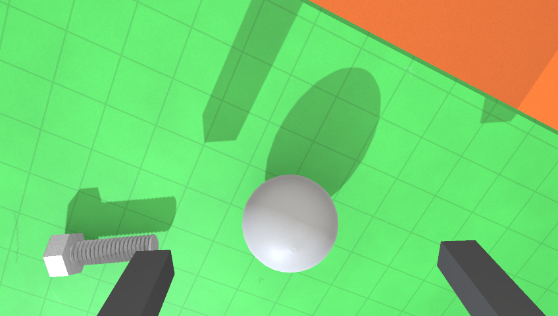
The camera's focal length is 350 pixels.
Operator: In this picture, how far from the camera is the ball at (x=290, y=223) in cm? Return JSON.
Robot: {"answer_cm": 13}
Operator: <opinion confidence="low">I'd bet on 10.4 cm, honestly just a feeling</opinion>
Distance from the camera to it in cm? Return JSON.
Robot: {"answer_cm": 13}
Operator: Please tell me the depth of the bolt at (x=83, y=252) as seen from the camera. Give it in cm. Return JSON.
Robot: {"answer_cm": 16}
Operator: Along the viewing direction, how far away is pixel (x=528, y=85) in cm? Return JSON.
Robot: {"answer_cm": 103.5}
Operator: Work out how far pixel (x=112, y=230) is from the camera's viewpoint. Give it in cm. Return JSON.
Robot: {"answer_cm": 17.2}
